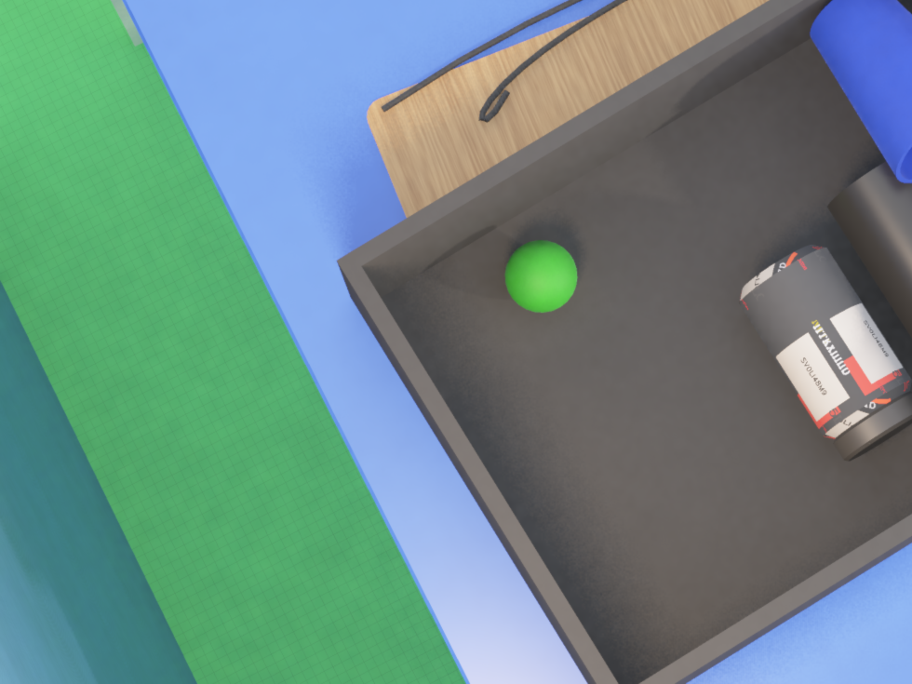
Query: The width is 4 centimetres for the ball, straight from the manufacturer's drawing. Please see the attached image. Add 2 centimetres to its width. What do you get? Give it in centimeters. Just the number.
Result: 6
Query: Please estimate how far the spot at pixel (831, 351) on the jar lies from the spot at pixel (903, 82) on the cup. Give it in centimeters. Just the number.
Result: 16
